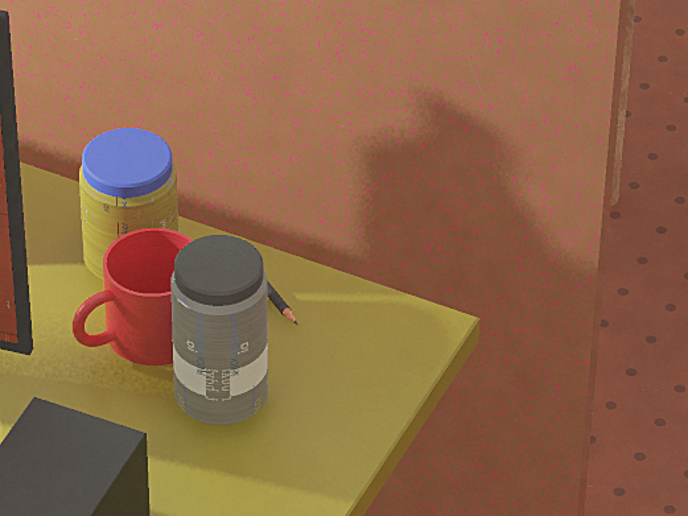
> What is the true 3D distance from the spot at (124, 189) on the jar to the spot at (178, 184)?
0.5 m.
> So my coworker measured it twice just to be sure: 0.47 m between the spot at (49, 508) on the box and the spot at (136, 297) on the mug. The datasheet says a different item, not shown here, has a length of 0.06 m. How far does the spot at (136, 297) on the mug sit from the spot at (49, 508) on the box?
0.47 m.
